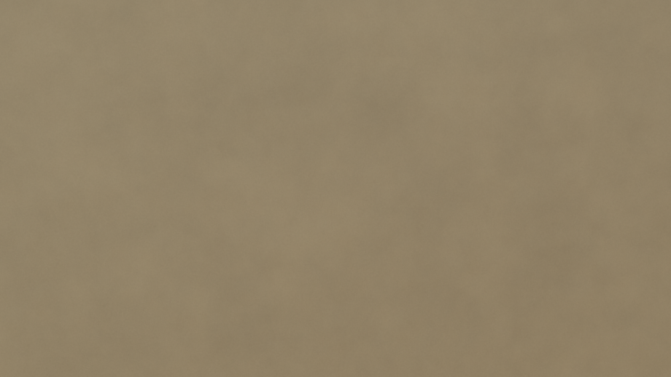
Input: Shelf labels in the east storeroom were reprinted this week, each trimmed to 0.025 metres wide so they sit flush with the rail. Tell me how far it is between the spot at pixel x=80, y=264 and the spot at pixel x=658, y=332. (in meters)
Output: roughly 0.38 metres
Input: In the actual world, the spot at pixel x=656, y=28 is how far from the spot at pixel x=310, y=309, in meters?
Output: roughly 0.29 metres
